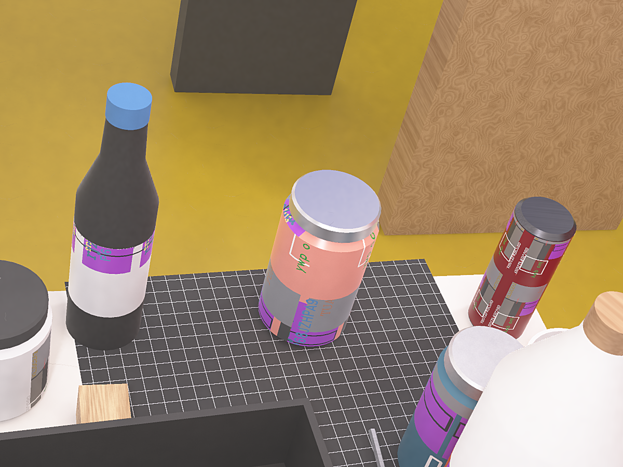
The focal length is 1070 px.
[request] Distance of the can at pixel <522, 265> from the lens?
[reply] The camera is 88.4 cm from the can at pixel <522, 265>.
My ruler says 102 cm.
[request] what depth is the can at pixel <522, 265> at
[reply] Based on your figure, 102 cm.
